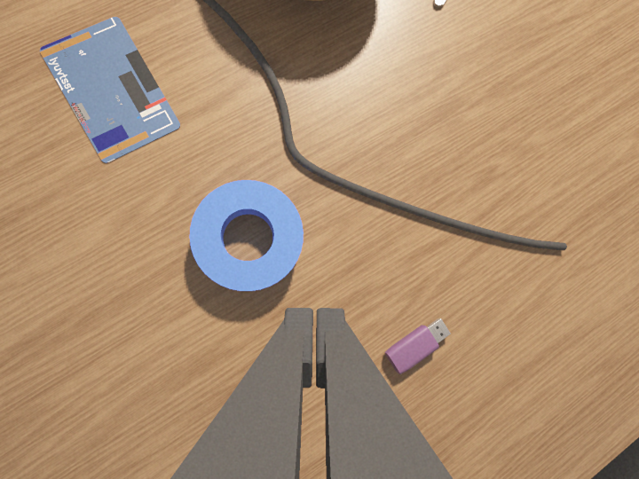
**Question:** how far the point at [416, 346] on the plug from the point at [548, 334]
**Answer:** About 0.102 m.

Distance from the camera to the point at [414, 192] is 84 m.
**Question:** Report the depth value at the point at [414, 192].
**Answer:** 84 m can't be right. It looks like about 0.29 m.

